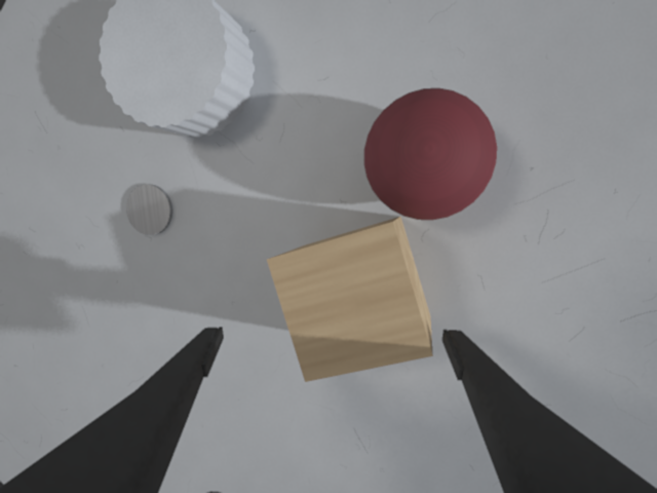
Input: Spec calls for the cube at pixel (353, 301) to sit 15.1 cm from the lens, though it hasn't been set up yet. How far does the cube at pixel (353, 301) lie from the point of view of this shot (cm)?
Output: 11.4 cm
